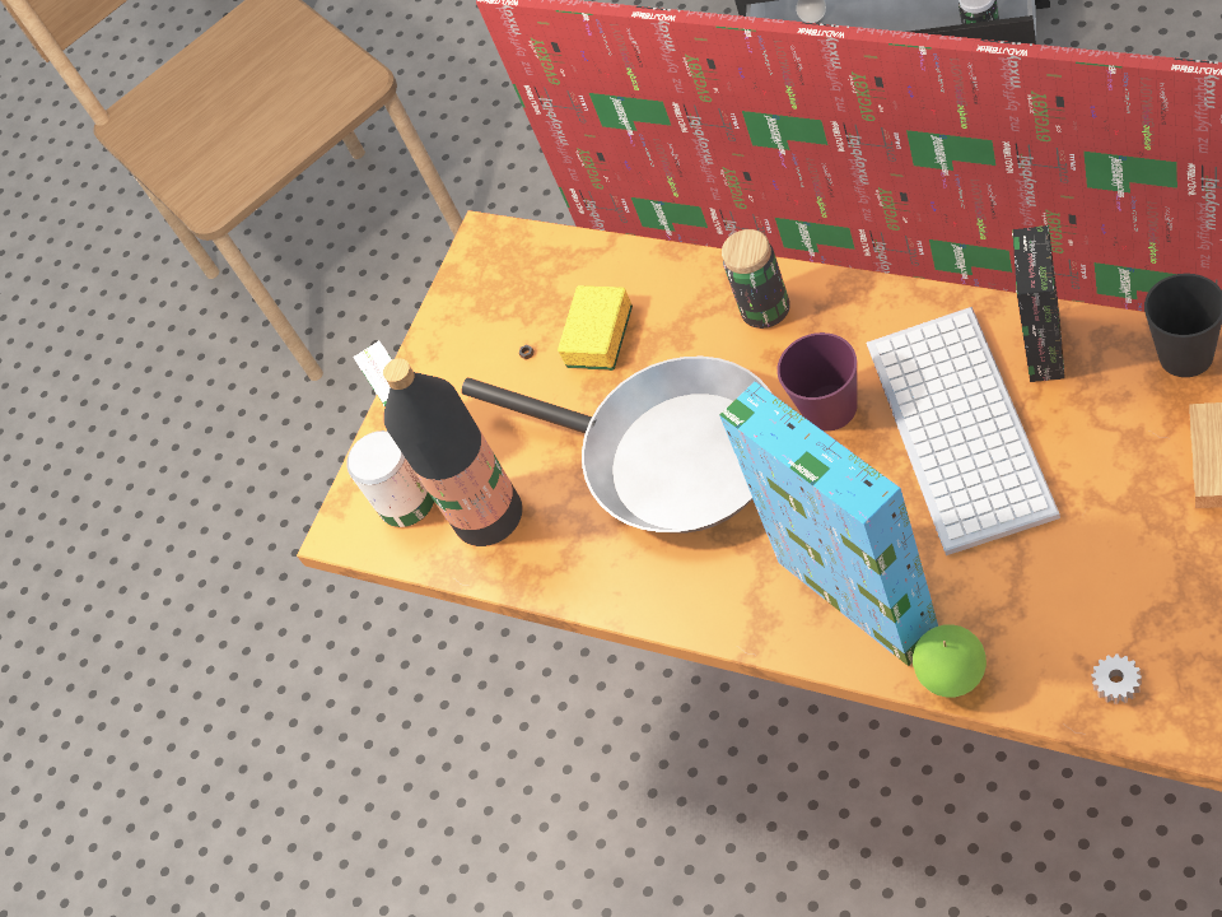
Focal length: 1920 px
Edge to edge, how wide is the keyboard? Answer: 13cm
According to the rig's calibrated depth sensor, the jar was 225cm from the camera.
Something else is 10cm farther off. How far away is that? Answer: 235cm
